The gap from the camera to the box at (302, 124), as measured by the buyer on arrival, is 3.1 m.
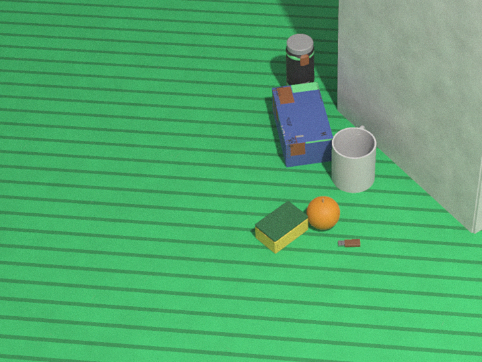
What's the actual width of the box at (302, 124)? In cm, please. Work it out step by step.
Depth ≈ 310.0 cm (given)
Opposite edges: (278, 130), (327, 118)
Size in the image = √((327 - 278)² + (130 - 118)²) = 50 px
Focal length ≈ 1180 px
Real size = depth · size in the image / focal length = 310.0 · 50 / 1180 = 13.1 cm
